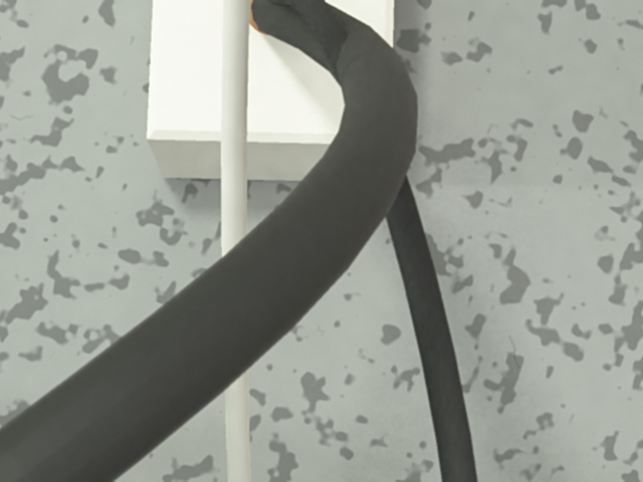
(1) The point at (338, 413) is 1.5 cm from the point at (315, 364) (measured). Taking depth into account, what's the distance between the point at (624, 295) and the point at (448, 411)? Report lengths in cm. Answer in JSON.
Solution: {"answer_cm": 23}
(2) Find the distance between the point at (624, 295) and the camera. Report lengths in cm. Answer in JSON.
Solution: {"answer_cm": 58.1}
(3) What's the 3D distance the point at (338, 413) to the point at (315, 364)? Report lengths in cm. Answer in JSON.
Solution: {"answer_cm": 1.5}
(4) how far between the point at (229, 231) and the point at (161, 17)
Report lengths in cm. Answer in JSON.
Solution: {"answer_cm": 13.6}
